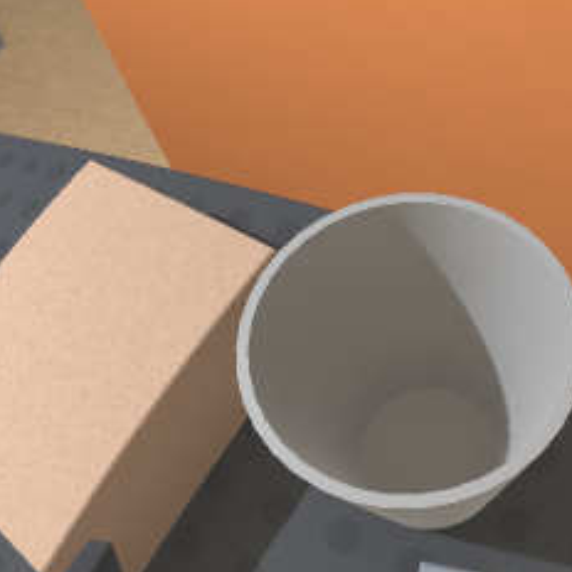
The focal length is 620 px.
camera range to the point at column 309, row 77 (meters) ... 0.761
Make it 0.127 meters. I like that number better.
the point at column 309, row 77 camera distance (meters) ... 0.761
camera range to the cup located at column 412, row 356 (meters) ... 0.214
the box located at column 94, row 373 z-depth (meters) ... 0.206
